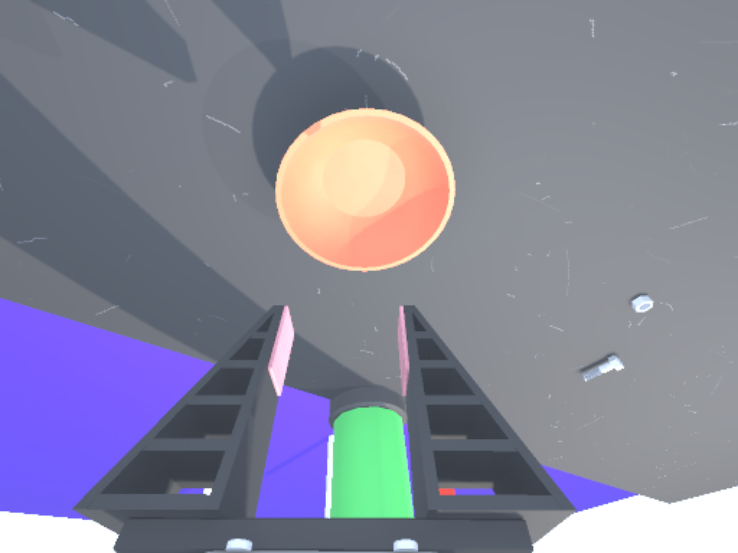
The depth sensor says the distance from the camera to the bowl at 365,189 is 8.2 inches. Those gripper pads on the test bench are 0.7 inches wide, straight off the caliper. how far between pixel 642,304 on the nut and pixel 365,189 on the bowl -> 10.3 inches
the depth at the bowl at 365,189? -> 8.2 inches
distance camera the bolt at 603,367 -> 13.8 inches
